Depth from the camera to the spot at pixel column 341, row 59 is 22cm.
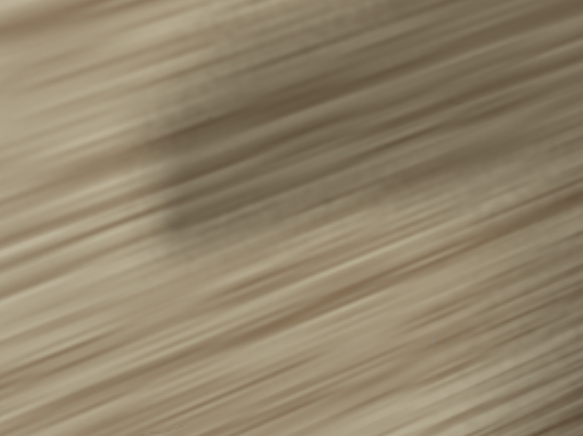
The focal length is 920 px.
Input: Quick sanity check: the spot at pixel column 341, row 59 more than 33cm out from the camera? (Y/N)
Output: N
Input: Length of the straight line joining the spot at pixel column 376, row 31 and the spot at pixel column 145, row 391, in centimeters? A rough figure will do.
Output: 11cm
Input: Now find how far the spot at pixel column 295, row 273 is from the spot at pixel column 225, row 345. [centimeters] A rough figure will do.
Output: 3cm
